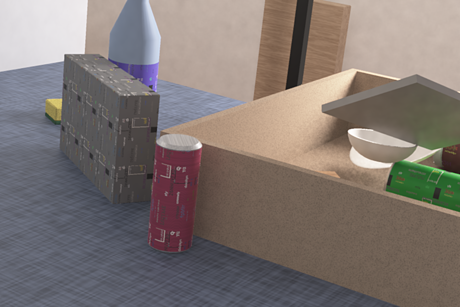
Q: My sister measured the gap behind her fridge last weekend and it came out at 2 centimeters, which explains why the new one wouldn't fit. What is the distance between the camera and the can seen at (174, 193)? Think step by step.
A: Actual size: about 5.2 cm
Opposite edges: (152, 191), (196, 196)
Size in the image = sqrt((196 - 152)^2 + (196 - 191)^2) = 44 px
Focal length: about 880 px
Distance = focal length * actual size / size in the image = 880 * 5.2 / 44 = 104.0 cm
